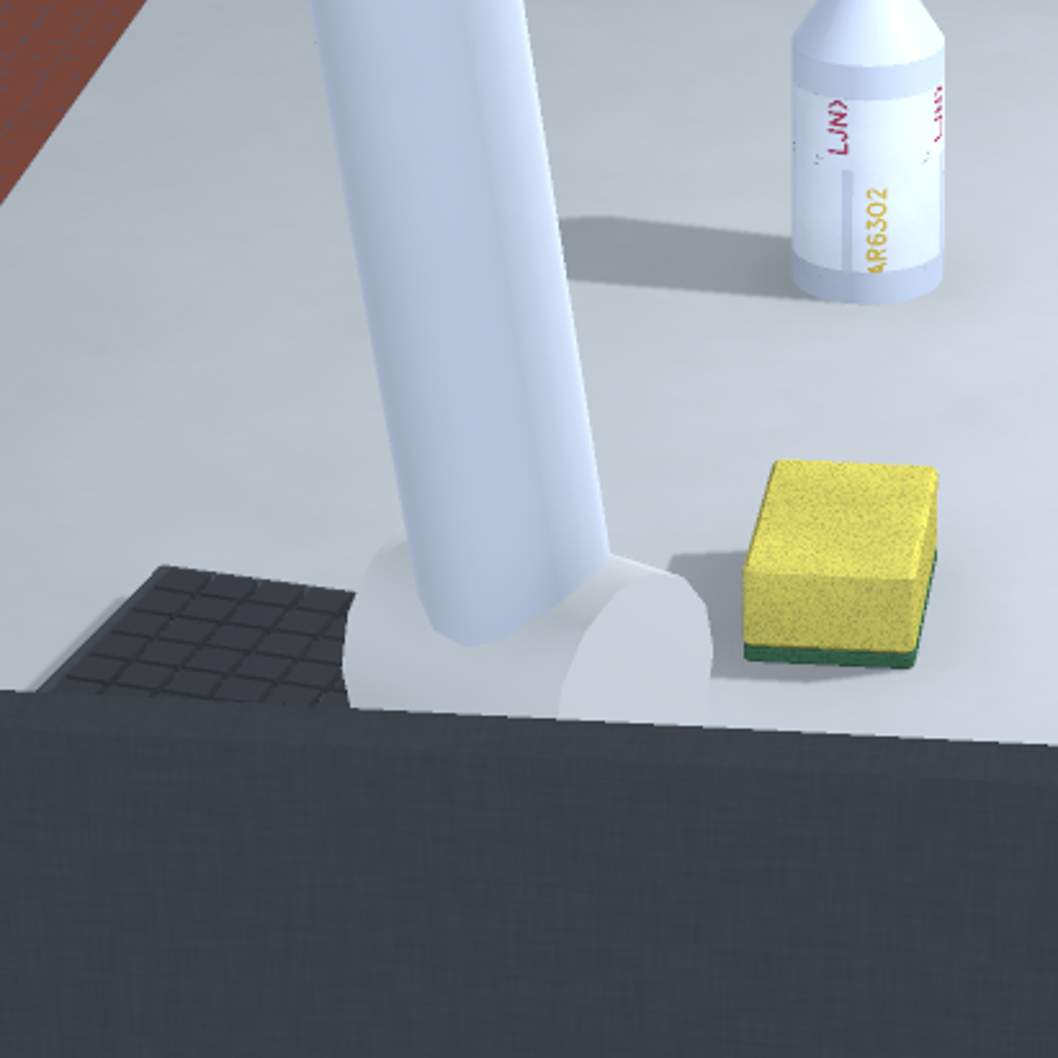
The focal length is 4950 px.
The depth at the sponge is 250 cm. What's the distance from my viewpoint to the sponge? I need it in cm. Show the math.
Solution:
Depth ≈ 250.0 cm (as stated)
So the depth is 250.0 cm.
